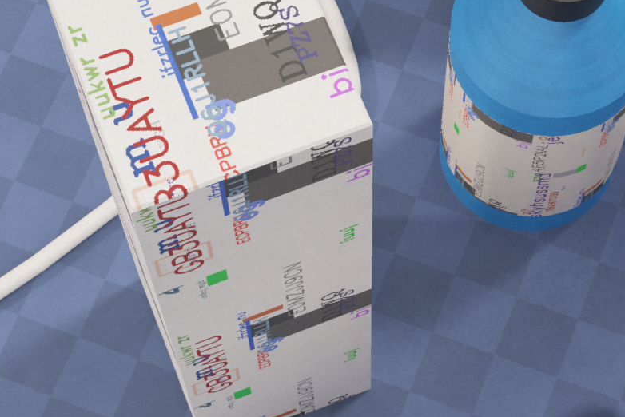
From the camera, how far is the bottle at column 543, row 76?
58.3 centimetres.
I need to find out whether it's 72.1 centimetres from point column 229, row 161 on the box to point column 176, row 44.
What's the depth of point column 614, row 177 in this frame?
68.9 centimetres.
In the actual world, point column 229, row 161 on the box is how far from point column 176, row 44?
3.5 centimetres.
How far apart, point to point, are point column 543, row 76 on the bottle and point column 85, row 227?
19.2 centimetres.
